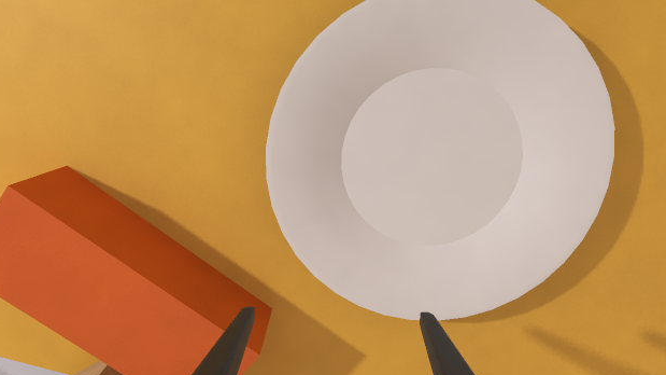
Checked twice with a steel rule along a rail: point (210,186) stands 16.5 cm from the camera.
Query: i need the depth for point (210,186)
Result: 16.5 cm.
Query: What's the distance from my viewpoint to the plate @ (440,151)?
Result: 15.7 cm.
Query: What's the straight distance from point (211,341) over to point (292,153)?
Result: 7.2 cm.
